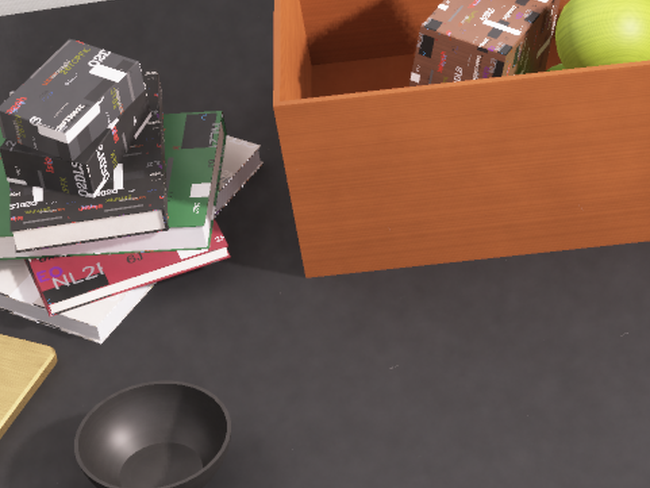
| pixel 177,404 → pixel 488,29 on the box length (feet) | 1.2 |
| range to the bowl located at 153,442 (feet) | 9.8 |
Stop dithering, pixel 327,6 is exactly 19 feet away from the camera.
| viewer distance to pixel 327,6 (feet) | 19 |
